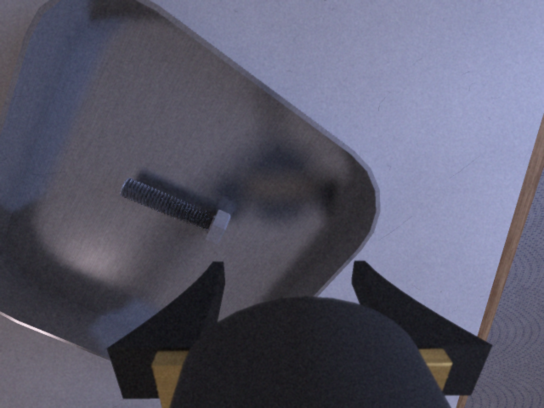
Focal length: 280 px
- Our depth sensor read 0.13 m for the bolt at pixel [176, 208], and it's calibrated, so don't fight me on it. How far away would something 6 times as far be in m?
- 0.78 m
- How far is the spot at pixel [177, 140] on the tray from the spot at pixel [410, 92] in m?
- 0.107 m
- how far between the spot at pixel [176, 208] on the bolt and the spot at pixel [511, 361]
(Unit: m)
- 1.457 m
